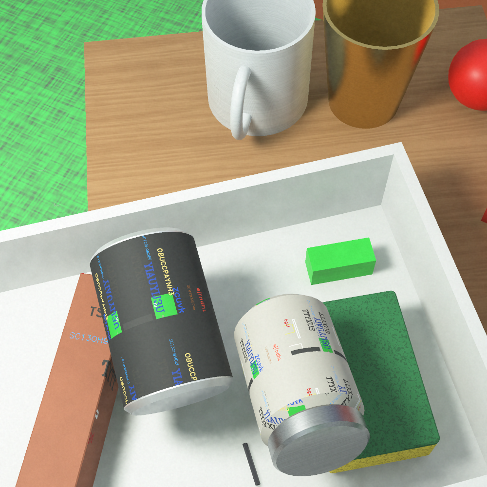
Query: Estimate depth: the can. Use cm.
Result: approximately 50.8 centimeters
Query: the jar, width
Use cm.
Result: approximately 6.4 centimeters
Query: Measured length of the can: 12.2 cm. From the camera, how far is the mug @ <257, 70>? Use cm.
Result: approximately 64.1 centimeters
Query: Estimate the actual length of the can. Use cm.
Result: 12.2 centimeters
